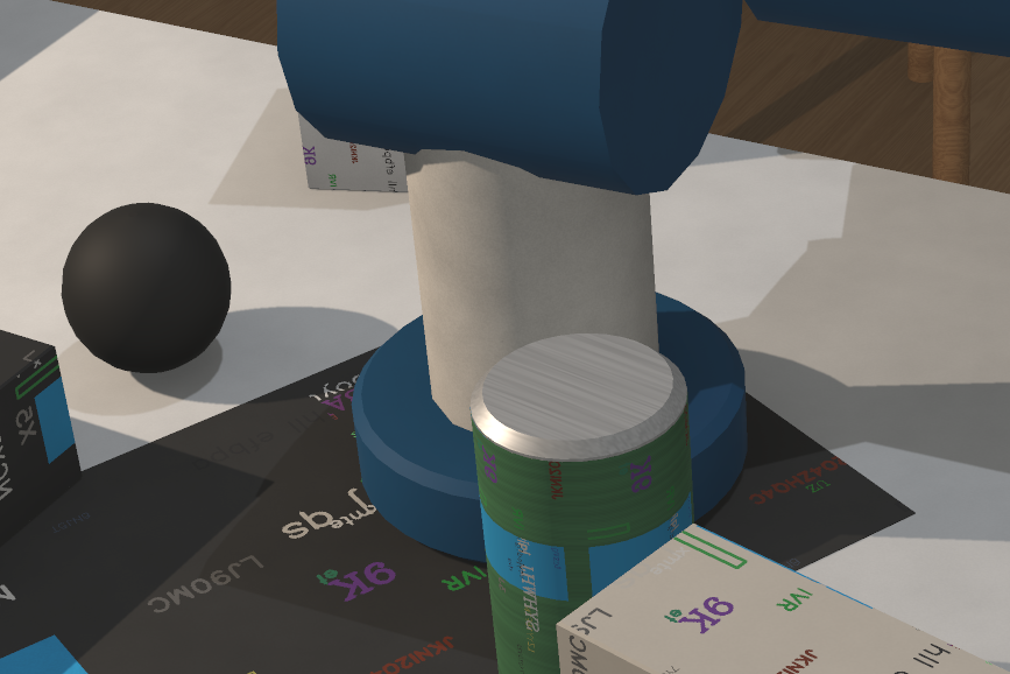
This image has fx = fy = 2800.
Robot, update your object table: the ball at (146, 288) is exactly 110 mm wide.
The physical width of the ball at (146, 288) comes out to 110 mm.
